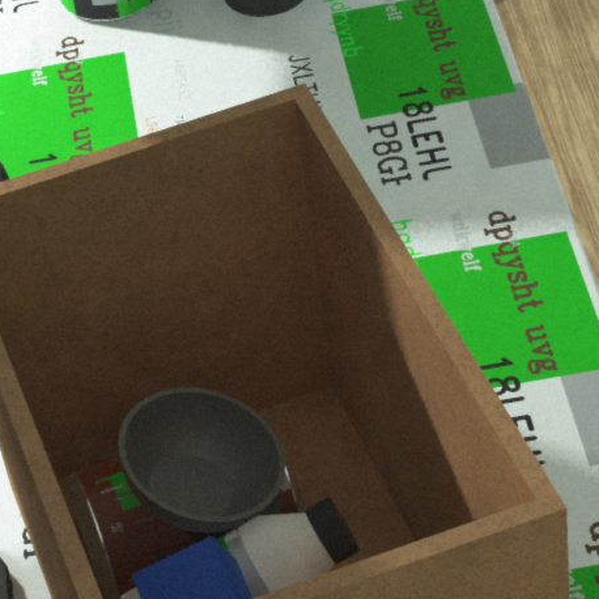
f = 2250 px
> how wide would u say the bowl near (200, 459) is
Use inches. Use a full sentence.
The physical width of the bowl near (200, 459) comes out to 3.2 inches.
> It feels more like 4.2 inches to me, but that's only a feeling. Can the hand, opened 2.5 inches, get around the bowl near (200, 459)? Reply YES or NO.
NO
